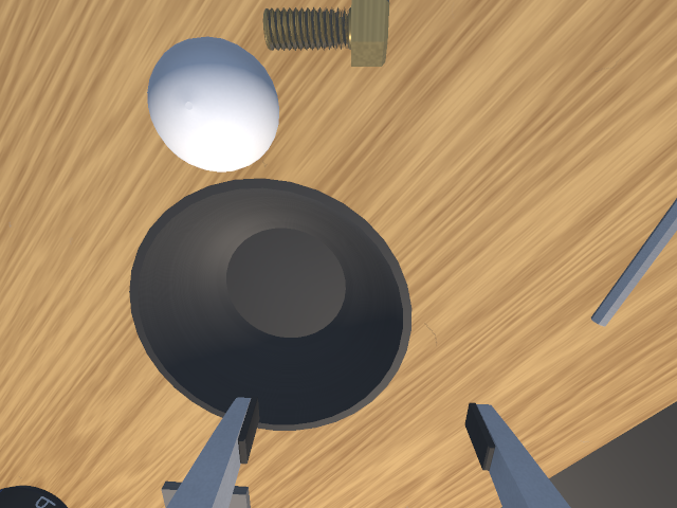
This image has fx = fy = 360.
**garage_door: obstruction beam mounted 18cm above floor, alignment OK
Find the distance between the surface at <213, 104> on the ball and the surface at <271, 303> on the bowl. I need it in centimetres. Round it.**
9

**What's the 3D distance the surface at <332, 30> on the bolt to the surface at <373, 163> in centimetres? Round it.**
5

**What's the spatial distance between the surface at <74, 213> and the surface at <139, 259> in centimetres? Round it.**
6

